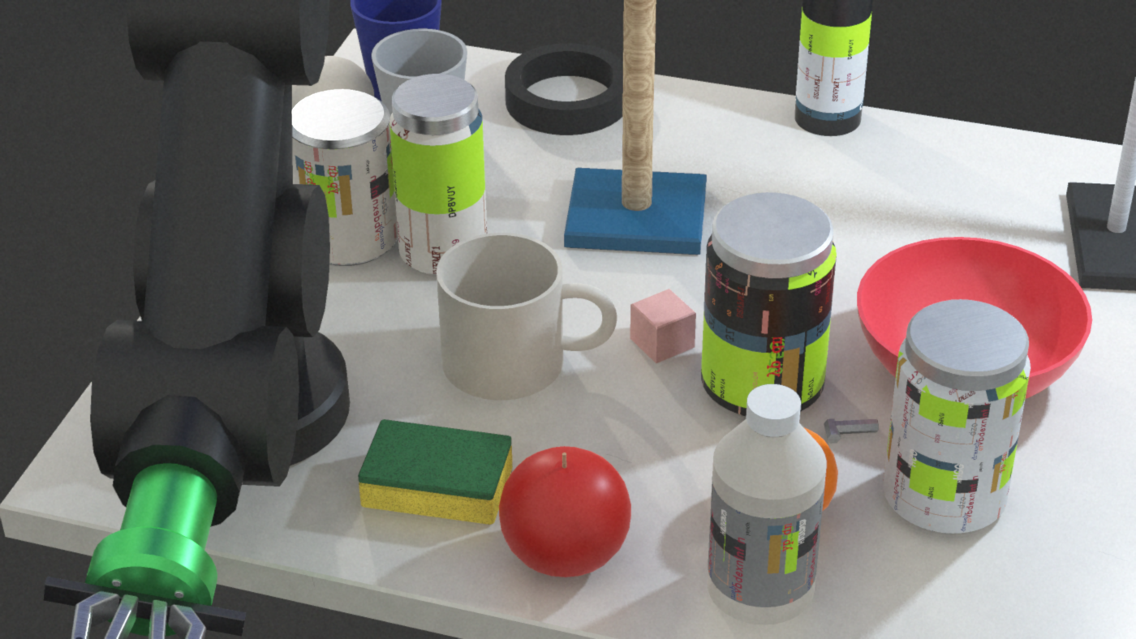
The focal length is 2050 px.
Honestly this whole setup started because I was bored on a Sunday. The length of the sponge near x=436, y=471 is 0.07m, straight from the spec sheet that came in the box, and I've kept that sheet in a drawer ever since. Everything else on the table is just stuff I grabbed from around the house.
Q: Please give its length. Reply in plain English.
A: Along its longest axis, the sponge near x=436, y=471 measures 0.07m.
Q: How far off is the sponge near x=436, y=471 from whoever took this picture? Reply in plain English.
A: The depth of the sponge near x=436, y=471 is 0.99m.
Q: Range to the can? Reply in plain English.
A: The camera is separated from the can by 1.11m.
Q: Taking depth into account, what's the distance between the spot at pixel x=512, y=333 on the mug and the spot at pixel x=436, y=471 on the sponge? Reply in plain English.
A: As the crow flies, the spot at pixel x=512, y=333 on the mug to the spot at pixel x=436, y=471 on the sponge is 0.09m.
